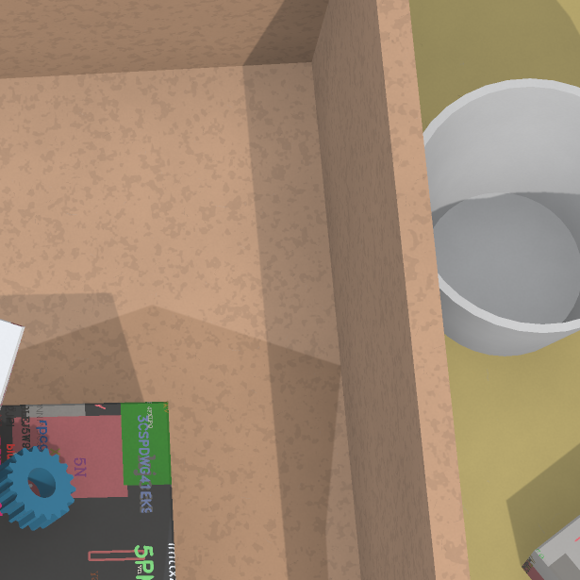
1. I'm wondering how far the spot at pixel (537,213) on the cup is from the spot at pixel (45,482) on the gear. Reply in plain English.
About 0.225 meters apart.
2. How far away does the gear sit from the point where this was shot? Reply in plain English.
Estimated at 1.068 meters.
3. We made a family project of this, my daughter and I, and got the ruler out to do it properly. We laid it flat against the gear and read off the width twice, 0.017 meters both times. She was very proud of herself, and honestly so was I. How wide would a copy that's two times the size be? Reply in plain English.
That would be 0.034 meters.
